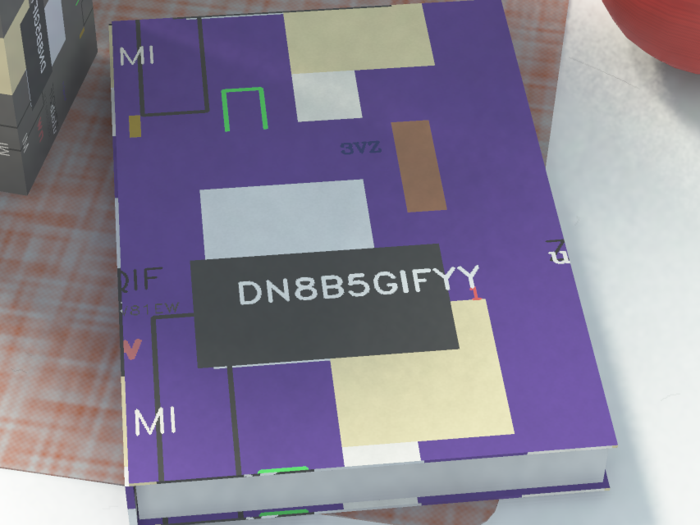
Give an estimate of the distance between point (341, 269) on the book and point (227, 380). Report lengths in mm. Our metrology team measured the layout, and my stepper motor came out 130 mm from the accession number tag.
49 mm
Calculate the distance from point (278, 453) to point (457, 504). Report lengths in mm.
49 mm
